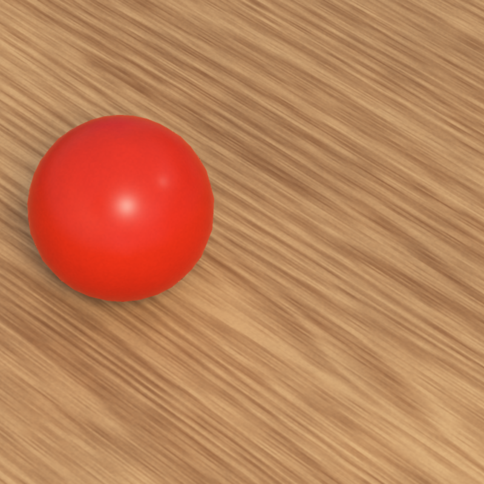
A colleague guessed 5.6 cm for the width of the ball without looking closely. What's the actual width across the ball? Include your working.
Depth ≈ 43.5 cm
Endpoints: (37, 250), (204, 166)
Apparent size = √((204 − 37)² + (250 − 166)²) = 187 px
Focal length ≈ 1930 px
Actual size = depth × apparent size ÷ focal length = 43.5 × 187 ÷ 1930 = 4.2 cm
